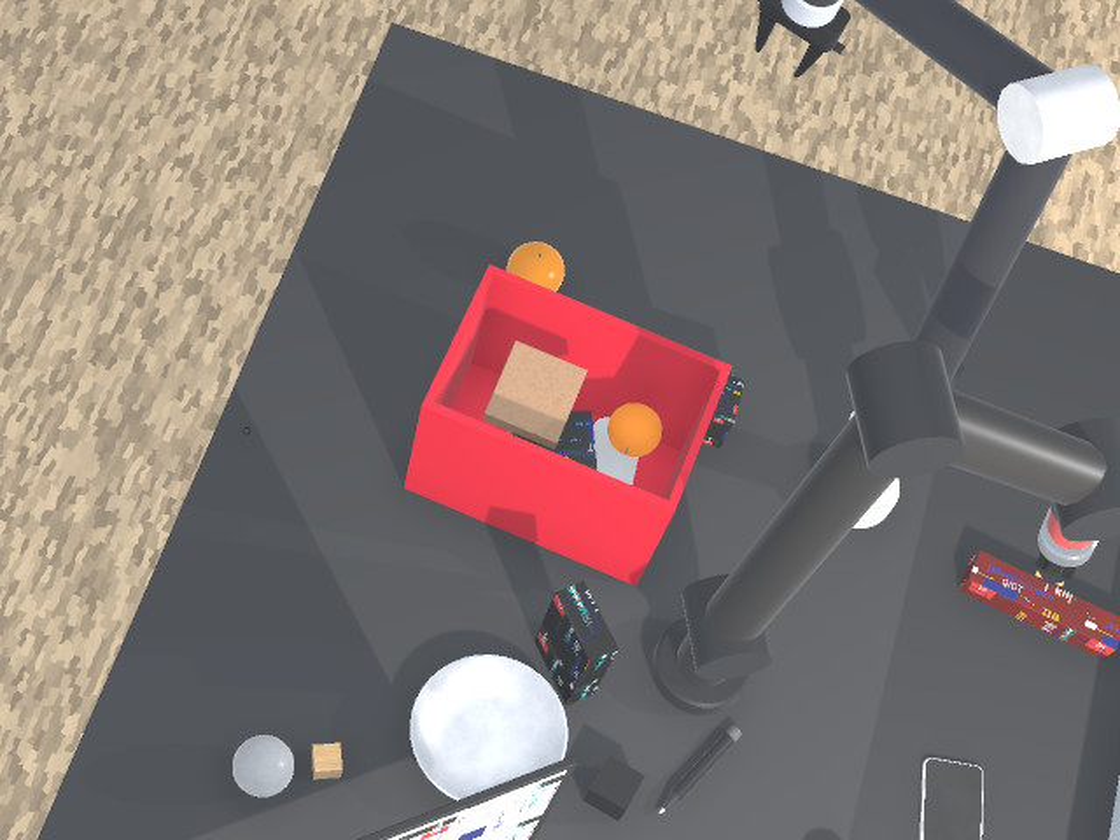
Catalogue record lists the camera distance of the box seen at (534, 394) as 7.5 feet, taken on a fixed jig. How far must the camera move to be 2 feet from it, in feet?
5.5 feet
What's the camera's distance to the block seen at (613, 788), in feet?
~7.3 feet
